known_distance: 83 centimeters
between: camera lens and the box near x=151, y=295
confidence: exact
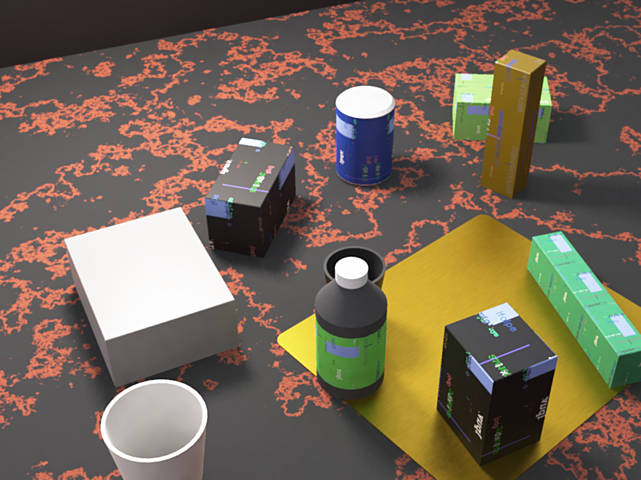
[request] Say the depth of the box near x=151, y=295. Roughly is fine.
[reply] It's 83 centimeters away.
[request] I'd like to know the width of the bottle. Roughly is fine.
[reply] 6 centimeters
